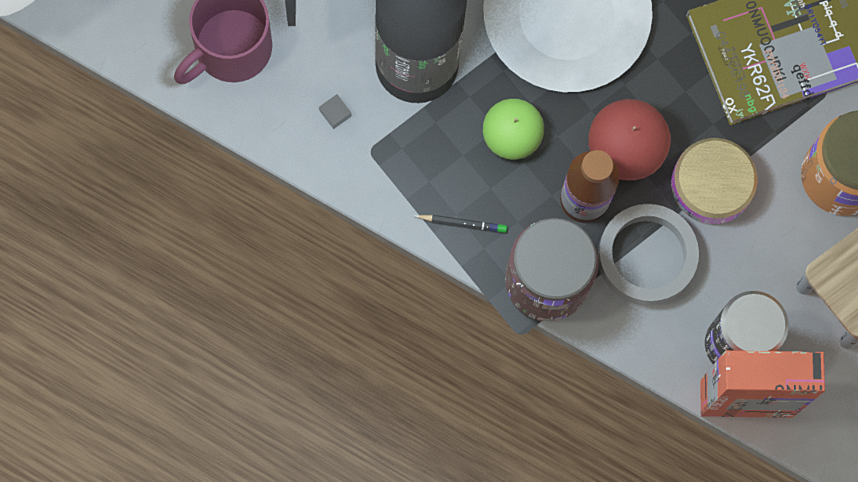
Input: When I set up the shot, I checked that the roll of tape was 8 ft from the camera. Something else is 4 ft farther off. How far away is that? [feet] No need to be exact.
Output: 12 ft
